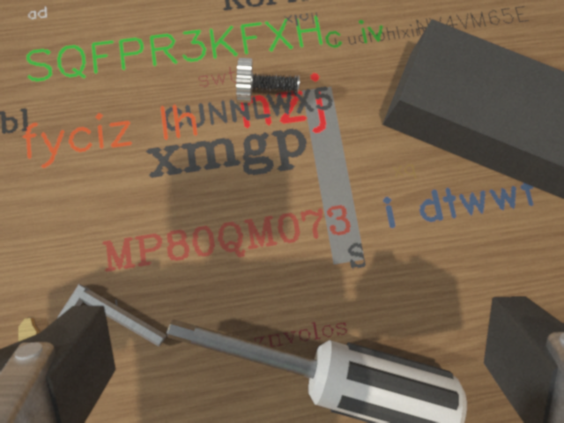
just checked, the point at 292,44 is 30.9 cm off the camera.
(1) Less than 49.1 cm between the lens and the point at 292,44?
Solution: yep
